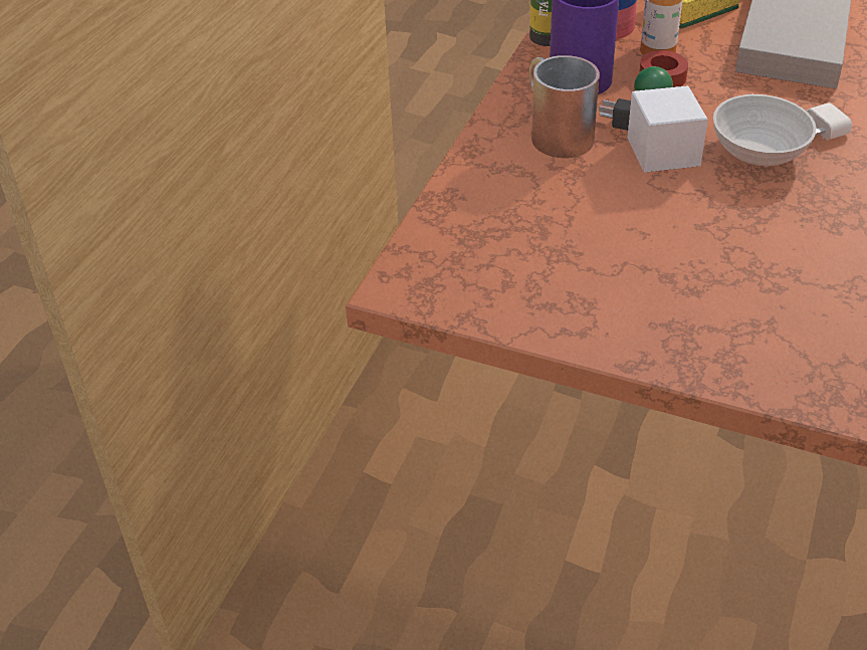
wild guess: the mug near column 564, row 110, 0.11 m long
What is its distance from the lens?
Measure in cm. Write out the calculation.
Actual size ≈ 10.6 cm
Endpoints: (564, 55), (564, 157)
Apparent size = 157 - 55 = 102 px
Focal length ≈ 1110 px
Distance from the camera = focal length × actual size / apparent size = 1110 × 10.6 / 102 = 115.4 cm
